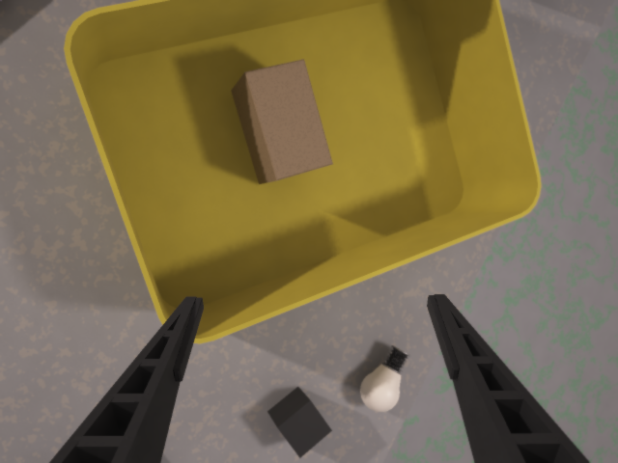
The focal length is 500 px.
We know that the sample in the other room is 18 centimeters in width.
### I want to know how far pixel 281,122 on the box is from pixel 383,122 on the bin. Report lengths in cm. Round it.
About 11 centimeters.

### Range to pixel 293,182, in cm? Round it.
About 37 centimeters.

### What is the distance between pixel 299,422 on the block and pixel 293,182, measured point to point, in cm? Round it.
About 17 centimeters.

